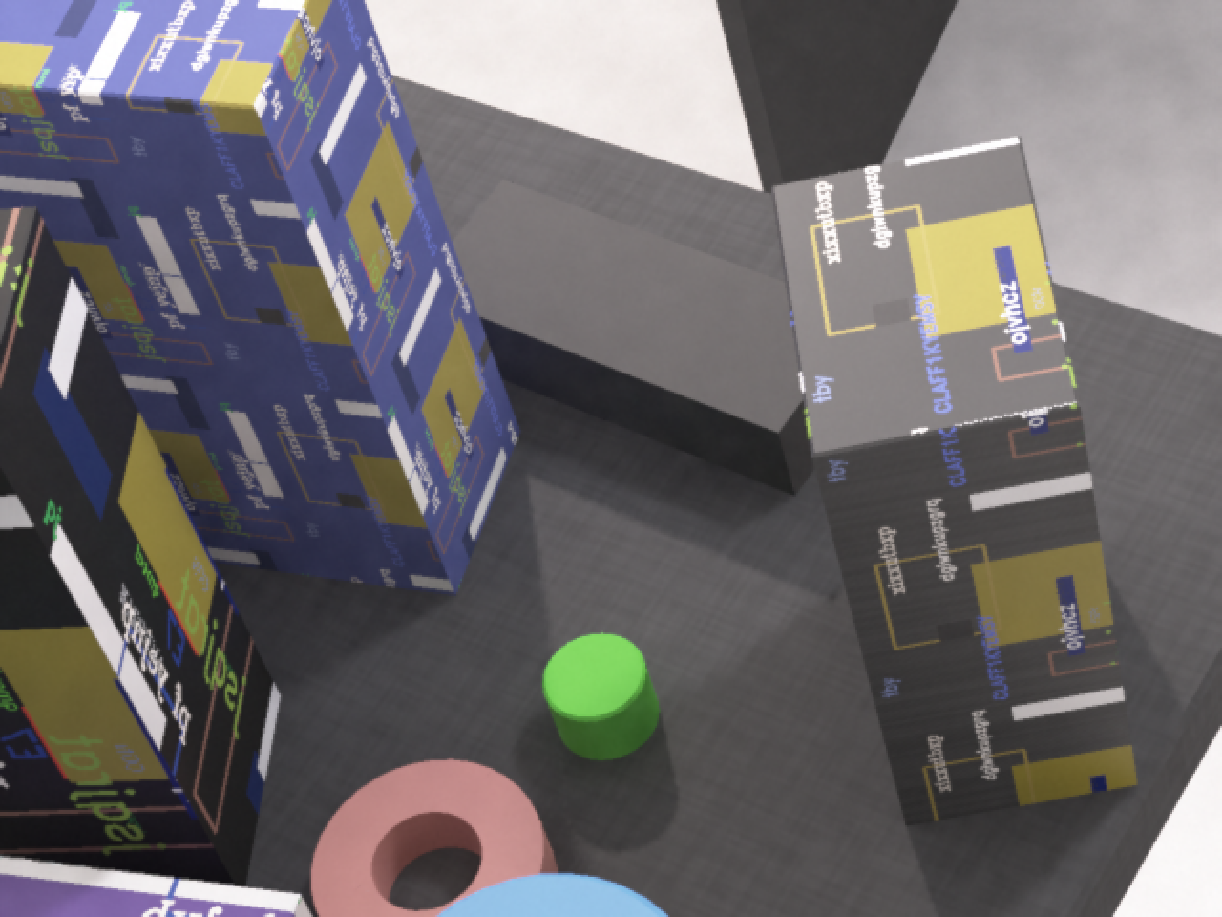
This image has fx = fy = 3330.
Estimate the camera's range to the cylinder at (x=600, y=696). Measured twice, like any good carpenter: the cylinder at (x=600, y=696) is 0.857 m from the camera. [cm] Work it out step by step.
Depth = 85.7 cm (from the question)
So the depth is 85.7 cm.
